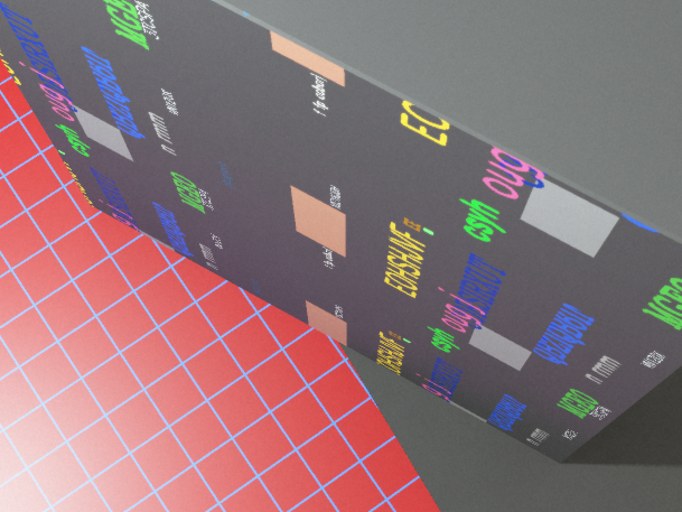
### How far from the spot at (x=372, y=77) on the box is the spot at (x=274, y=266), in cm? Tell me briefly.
~22.2 cm

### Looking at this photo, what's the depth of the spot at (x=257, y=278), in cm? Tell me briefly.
Somewhere near 54.3 cm.

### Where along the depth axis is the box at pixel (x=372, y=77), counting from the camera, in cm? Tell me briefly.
About 28.8 cm from the camera.

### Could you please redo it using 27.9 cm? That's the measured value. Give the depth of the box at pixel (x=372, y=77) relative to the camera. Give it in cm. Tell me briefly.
From what you told me, 27.9 cm.

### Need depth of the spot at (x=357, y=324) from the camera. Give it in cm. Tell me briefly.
Depth: 50.6 cm.

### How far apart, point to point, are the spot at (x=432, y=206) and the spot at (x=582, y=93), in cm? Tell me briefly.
6.4 cm

